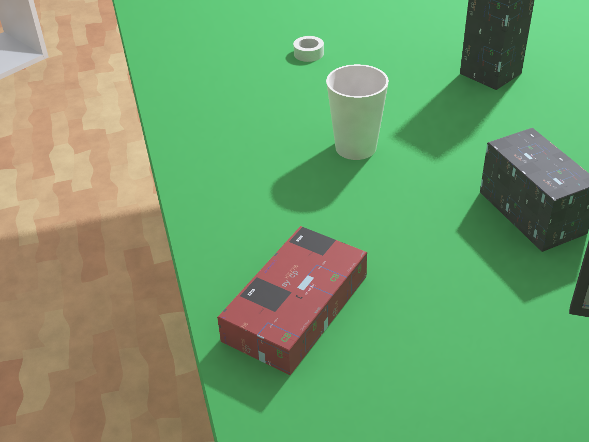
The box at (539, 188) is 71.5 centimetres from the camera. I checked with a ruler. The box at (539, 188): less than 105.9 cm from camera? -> yes
